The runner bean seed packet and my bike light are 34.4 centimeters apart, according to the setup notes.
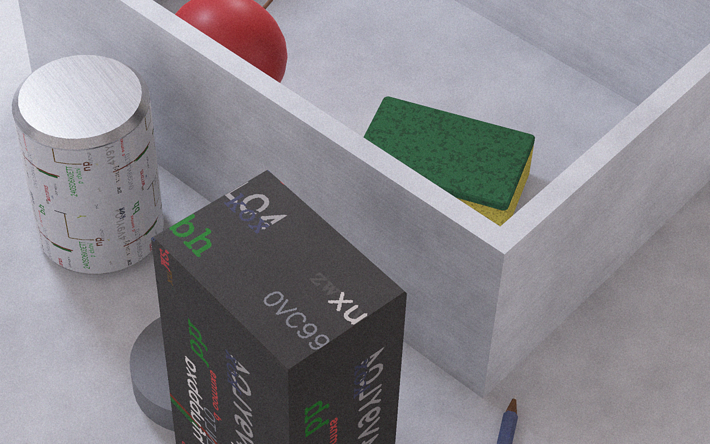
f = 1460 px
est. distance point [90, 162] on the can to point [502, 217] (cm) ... 24
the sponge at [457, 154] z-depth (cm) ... 86.8
